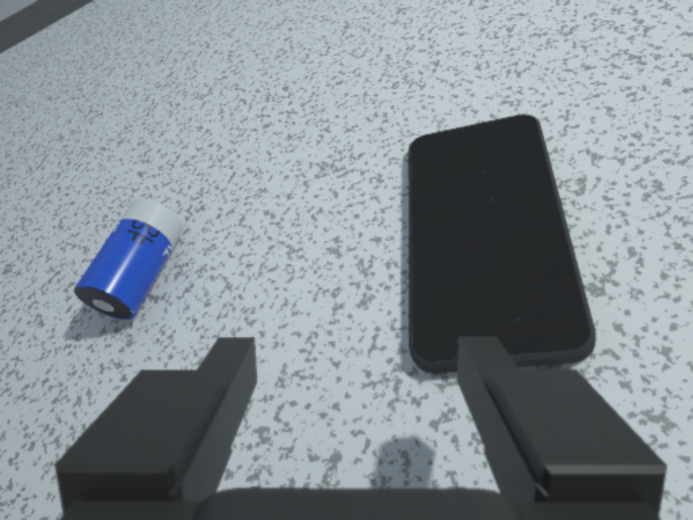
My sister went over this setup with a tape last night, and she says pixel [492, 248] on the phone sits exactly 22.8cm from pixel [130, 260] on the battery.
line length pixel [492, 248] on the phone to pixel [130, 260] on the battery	22.8cm.
